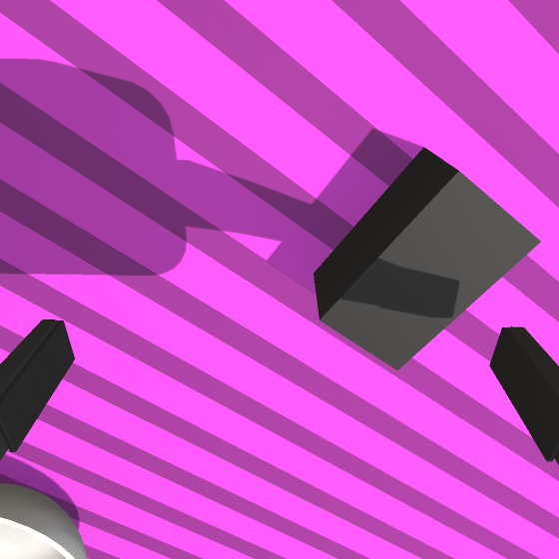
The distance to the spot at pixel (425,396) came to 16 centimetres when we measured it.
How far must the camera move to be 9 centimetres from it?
That comes to 7 centimetres.
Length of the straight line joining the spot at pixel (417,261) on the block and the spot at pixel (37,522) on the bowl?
I get 16.6 centimetres.
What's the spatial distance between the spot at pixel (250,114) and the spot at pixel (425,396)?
11.6 centimetres
